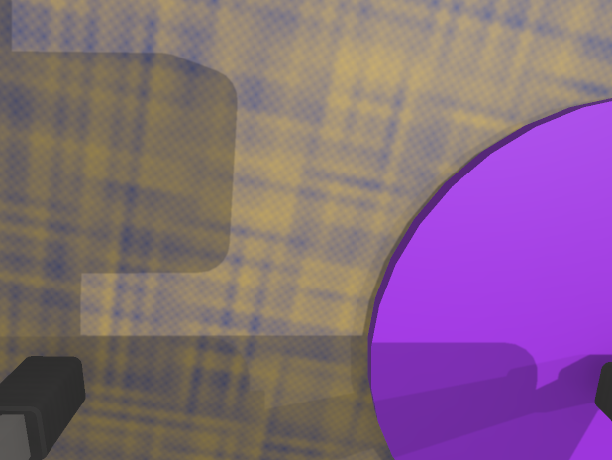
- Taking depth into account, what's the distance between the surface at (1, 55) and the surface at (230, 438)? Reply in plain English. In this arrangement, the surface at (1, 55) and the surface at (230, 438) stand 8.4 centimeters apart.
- The answer is 8.4 centimeters.
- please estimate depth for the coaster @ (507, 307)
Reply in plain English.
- Depth: 9.2 centimeters.
